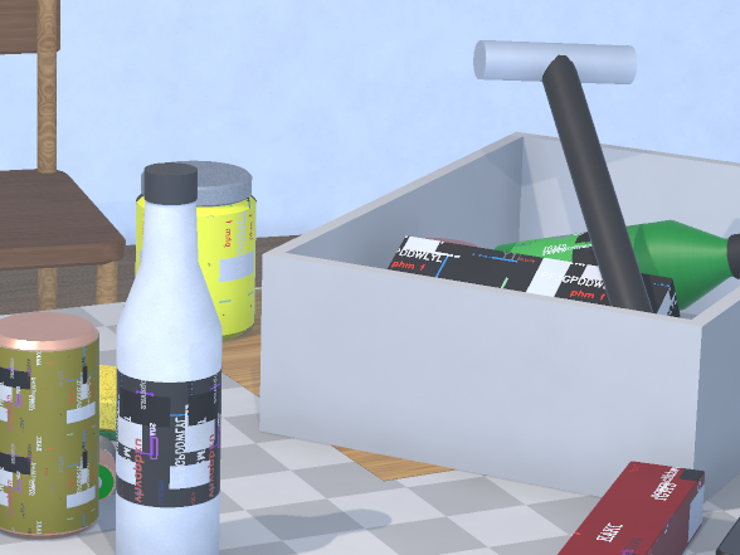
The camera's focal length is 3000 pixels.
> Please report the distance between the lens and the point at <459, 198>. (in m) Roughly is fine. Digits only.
2.2
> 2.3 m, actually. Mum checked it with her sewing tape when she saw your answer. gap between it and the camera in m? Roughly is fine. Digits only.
2.3
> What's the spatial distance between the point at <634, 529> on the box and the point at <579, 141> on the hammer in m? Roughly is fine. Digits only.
0.4
